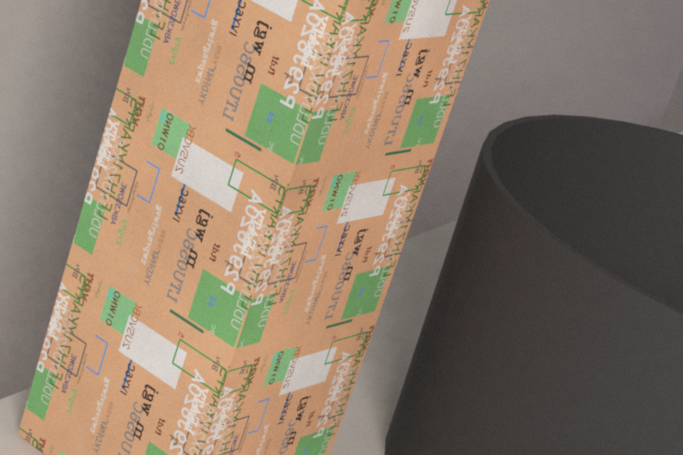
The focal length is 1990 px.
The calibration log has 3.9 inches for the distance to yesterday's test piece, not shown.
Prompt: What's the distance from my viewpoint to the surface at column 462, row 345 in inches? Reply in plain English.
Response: The depth is 25.2 inches.

